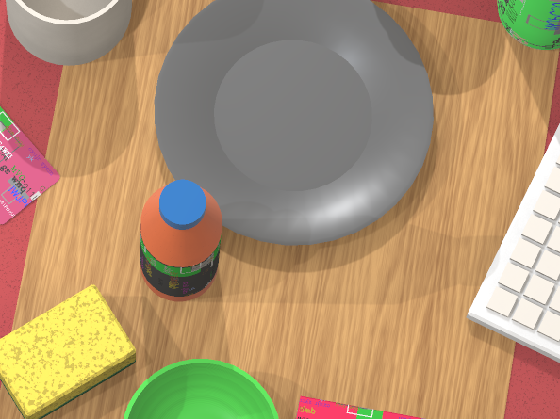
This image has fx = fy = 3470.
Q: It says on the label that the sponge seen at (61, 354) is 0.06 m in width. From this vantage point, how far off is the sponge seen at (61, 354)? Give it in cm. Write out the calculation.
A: Actual span: about 6.0 cm (from the question)
Endpoints: (39, 316), (84, 392)
Apparent span = sqrt((84 - 39)^2 + (392 - 316)^2) = 88 px
Distance from the camera = focal length * actual span / apparent span = 3470 * 6.0 / 88 = 236.6 cm
